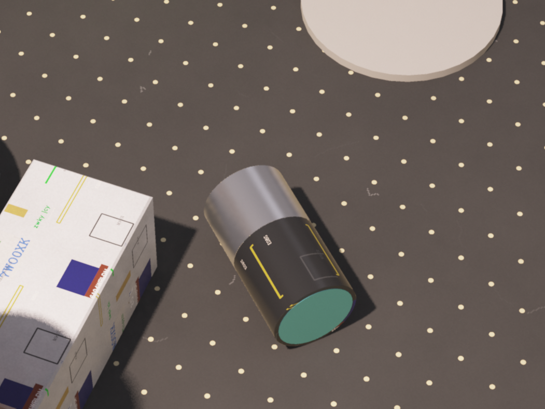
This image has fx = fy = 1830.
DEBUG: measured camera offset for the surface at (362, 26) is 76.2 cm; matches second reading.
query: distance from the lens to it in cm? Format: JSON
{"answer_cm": 76.2}

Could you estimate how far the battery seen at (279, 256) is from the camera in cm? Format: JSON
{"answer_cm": 65.4}

